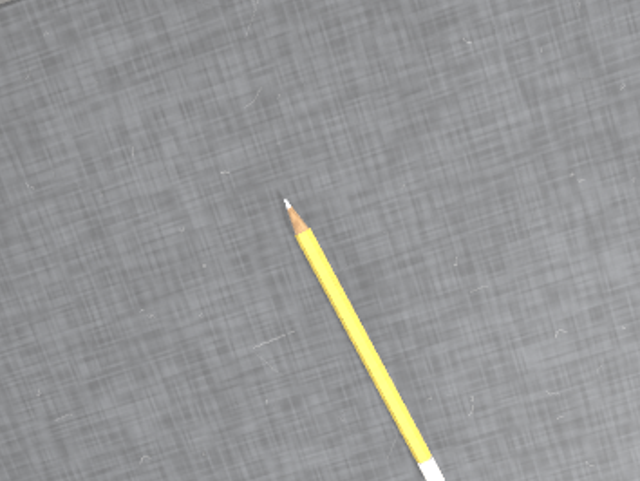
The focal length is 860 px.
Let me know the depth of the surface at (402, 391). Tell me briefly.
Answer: Roughly 375mm from the viewpoint.
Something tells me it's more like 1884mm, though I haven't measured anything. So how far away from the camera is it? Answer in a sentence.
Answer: It's 375mm away.
